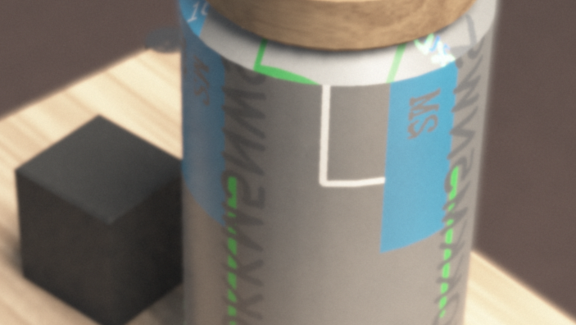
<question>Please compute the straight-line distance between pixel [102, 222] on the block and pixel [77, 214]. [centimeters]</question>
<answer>My estimate is 0.9 cm.</answer>
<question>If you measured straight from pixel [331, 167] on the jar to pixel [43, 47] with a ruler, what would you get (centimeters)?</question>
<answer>Close to 224.3 cm.</answer>
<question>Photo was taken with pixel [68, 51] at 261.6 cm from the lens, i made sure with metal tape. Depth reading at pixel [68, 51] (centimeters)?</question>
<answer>It's 261.6 cm away.</answer>
